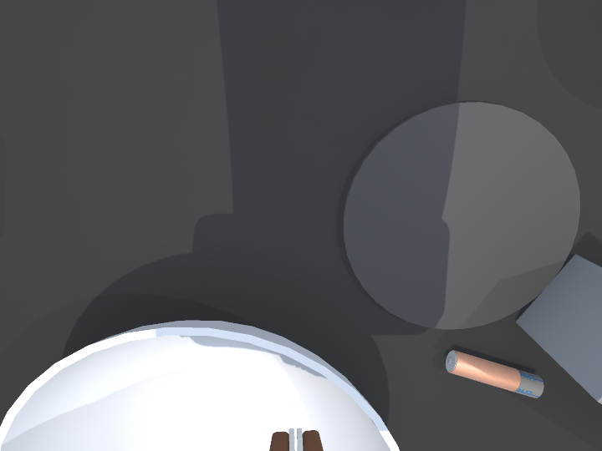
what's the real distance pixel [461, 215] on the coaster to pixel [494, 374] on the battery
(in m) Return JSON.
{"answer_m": 0.076}
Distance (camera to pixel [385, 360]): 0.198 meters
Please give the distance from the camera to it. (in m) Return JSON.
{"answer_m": 0.198}
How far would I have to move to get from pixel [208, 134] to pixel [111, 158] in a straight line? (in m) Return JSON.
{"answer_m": 0.043}
